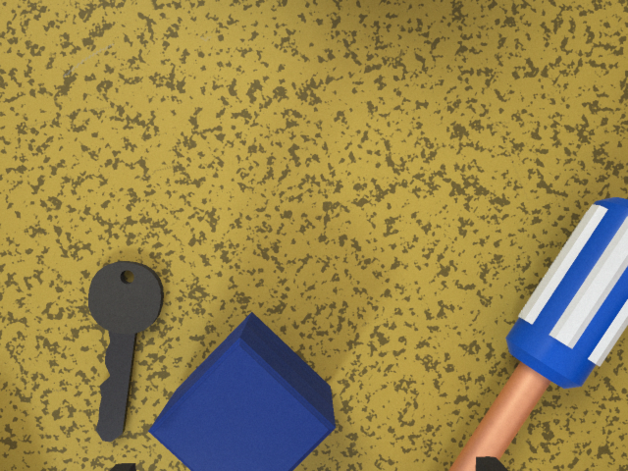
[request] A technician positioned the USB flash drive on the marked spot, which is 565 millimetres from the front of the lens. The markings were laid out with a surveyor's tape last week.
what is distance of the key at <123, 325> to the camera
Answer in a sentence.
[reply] I'd say 162 millimetres.
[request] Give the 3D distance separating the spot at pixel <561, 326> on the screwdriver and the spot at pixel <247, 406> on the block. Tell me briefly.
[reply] Roughly 82 millimetres in a straight line.
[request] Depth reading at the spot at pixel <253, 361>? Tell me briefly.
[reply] Maybe 134 millimetres.
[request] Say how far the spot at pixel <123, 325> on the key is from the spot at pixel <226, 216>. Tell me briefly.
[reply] 43 millimetres
